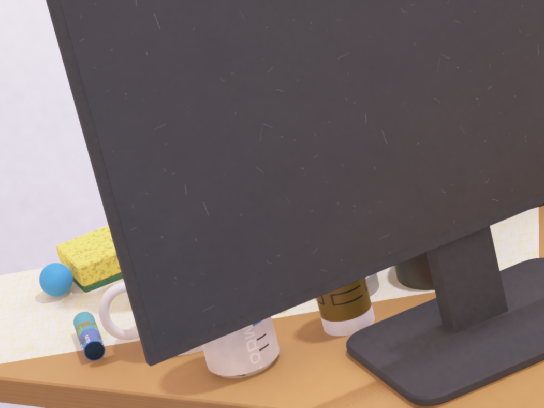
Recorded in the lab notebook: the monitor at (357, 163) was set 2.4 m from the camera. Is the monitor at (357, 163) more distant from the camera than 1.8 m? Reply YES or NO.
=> YES
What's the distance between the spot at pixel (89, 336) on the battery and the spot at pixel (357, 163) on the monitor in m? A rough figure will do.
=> approx. 0.4 m
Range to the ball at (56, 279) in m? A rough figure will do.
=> approx. 2.8 m
